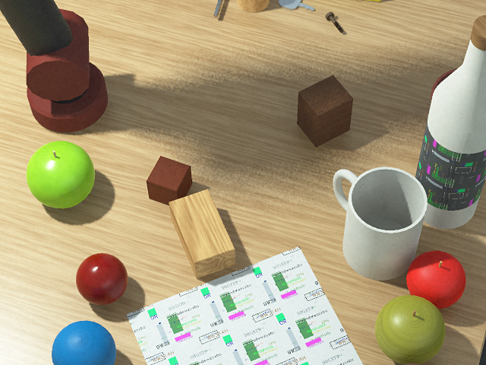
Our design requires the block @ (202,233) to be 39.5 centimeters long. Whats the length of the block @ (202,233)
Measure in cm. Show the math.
Depth ≈ 117.4 cm
Endpoints: (187, 196), (218, 270)
Size in the image = √((218 - 187)² + (270 - 196)²) = 80 px
Focal length ≈ 1040 px
Real size = depth × size in the image / focal length = 117.4 × 80 / 1040 = 9.0 cm
